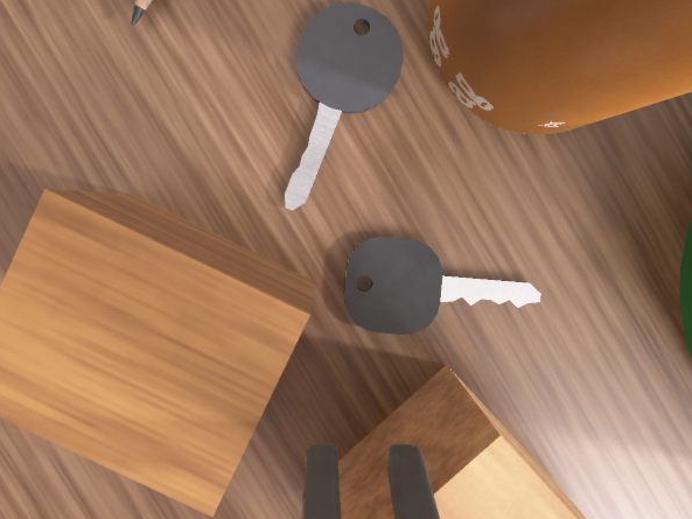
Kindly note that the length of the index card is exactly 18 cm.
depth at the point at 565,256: 15.8 cm.
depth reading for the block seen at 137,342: 10.8 cm.
